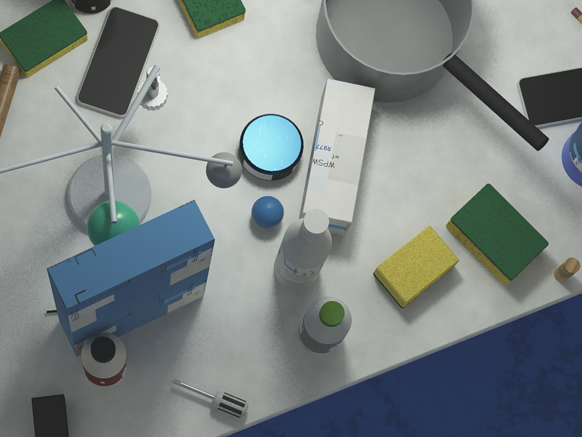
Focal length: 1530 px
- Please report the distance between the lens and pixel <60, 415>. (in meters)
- About 1.89 m from the camera.
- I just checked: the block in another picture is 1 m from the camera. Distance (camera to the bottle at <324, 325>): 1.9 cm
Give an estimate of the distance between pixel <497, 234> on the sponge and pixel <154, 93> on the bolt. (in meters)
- About 0.49 m apart.
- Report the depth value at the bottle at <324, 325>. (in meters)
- It looks closer to 1.88 m, so I'd double-check that 1.9 cm.
